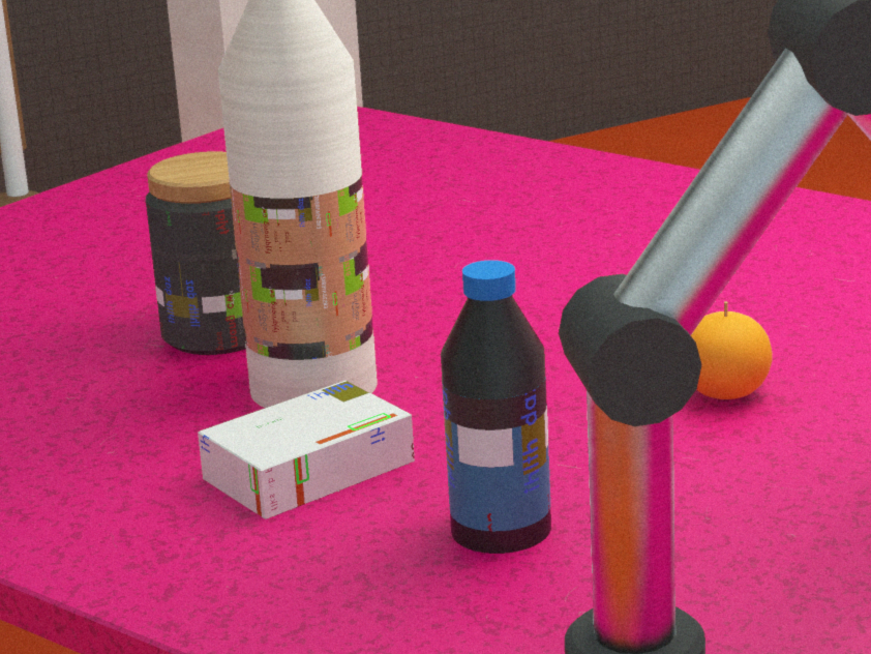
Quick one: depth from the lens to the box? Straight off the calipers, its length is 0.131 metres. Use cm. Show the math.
Actual span = 13.1 cm (given)
Edges: (210, 483), (408, 413)
Apparent span = √((408 − 210)² + (483 − 413)²) = 210 px
Focal length ≈ 1930 px
Distance = focal length × actual span ÷ apparent span = 1930 × 13.1 ÷ 210 = 120.4 cm
